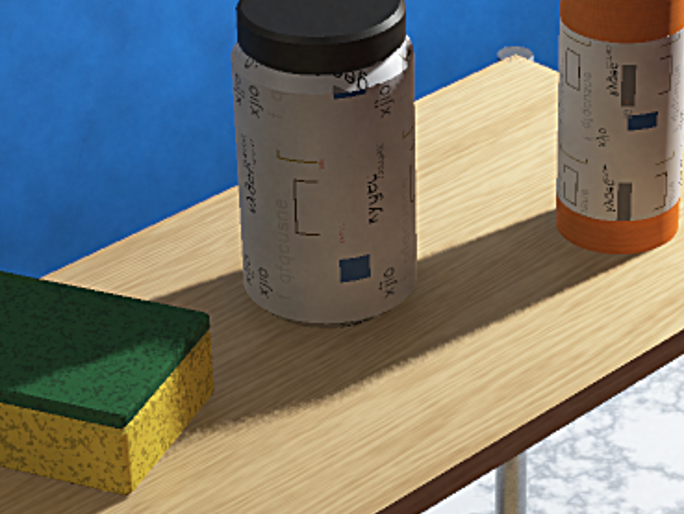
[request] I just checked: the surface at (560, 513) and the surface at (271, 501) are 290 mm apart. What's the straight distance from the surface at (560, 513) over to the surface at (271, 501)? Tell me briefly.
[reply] 290 mm
